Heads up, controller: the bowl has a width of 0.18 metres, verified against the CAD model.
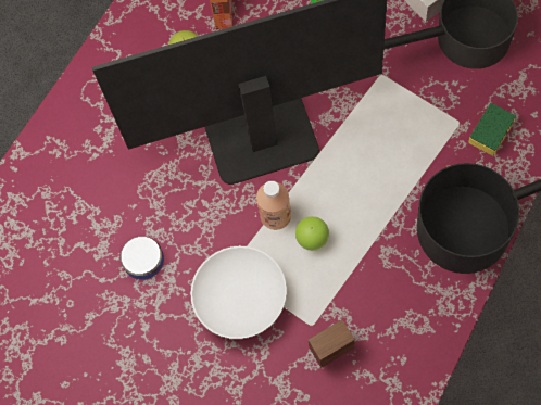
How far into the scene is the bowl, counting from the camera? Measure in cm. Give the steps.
Actual size ≈ 18.0 cm, as given
Endpoints: (206, 324), (272, 258)
Apparent size = sqrt((272 - 206)^2 + (324 - 258)^2) = 93 px
Focal length ≈ 1070 px
Distance from the camera = focal length * actual size / apparent size = 1070 * 18.0 / 93 = 207.1 cm
